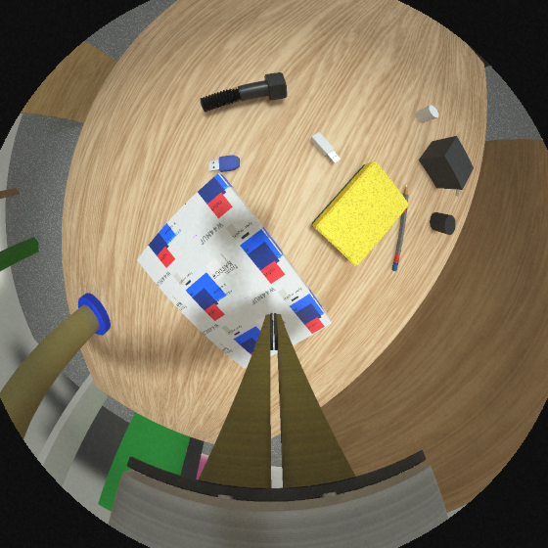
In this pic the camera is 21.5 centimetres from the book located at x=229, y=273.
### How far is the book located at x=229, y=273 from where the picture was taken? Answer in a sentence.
The depth of the book located at x=229, y=273 is 21.5 centimetres.

